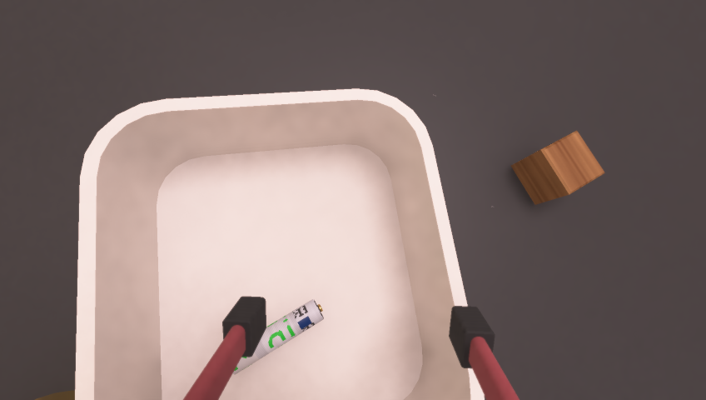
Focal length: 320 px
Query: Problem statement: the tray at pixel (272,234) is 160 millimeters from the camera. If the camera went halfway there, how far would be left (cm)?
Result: 8 cm
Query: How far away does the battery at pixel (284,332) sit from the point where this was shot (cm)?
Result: ~14.1 cm
